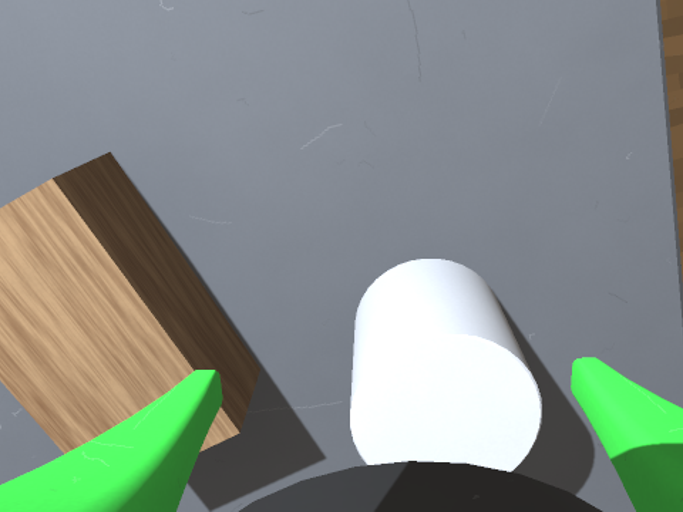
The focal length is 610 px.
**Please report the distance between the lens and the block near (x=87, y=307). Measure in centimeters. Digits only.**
15.4

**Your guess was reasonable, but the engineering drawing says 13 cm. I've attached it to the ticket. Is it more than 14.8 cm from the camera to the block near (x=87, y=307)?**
nope

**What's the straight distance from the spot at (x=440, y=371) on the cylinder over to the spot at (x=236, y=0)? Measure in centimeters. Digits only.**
9

